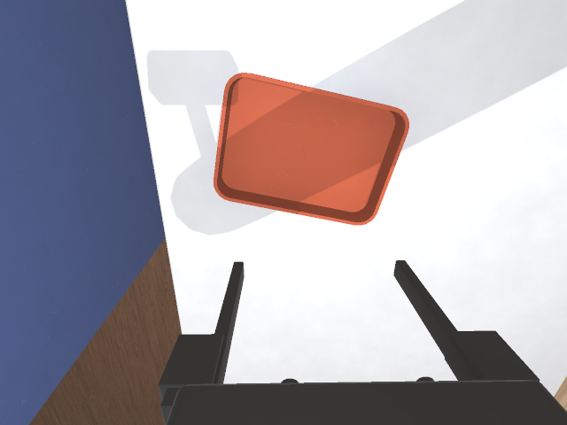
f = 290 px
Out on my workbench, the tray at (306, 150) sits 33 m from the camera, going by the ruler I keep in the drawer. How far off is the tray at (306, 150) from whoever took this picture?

It looks closer to 33 cm, so I'd double-check that 33 m.

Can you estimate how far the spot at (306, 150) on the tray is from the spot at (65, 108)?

62.8 cm.

